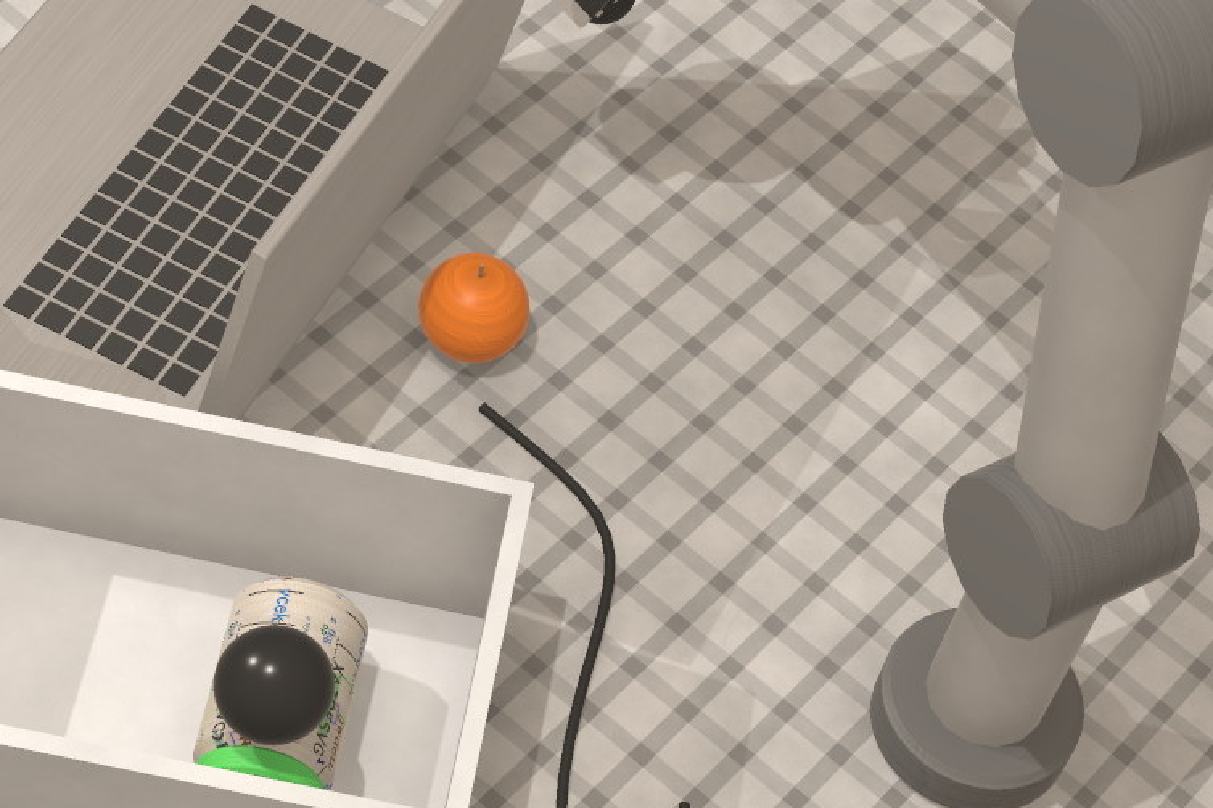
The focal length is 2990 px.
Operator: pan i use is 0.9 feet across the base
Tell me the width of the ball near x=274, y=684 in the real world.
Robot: Approximately 0.2 feet.
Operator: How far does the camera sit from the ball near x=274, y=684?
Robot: Approximately 4.5 feet.
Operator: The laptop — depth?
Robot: Approximately 5.5 feet.
